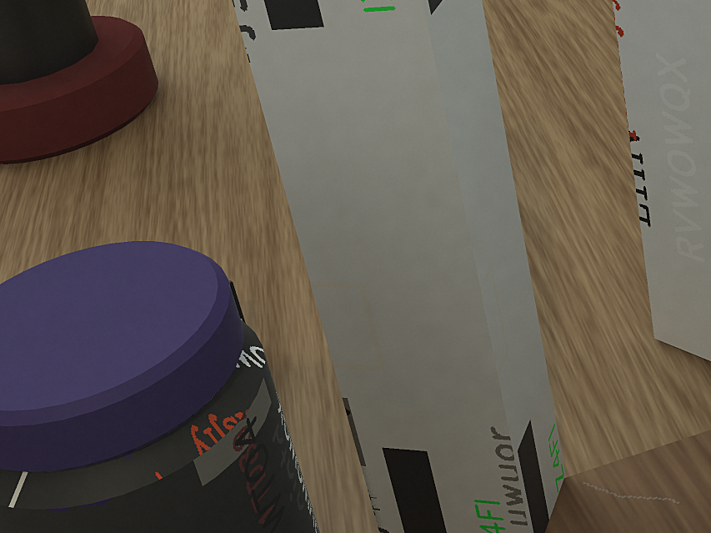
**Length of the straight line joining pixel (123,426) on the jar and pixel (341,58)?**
10cm

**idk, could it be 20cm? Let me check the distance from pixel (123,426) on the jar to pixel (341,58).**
10cm

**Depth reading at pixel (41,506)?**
25.4cm

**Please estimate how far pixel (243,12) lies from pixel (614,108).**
32cm

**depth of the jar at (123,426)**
24.9cm

